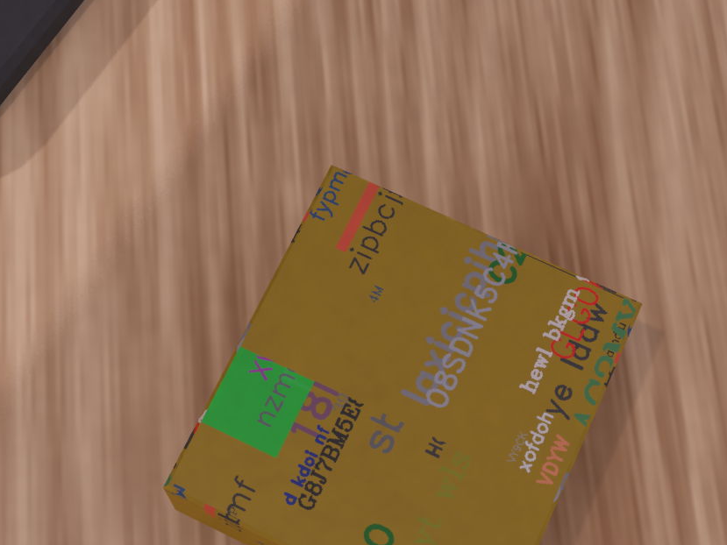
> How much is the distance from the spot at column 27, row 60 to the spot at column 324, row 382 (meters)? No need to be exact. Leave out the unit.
0.11
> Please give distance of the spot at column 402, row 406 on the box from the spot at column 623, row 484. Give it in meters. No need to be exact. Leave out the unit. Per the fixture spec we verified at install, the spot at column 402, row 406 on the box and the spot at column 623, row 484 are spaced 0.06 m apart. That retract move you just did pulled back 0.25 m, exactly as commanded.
0.06
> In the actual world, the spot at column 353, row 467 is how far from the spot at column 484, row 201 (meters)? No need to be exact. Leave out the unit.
0.08
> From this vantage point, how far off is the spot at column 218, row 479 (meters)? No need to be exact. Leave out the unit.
0.28
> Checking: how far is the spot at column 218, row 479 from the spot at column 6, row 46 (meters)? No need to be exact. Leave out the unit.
0.12
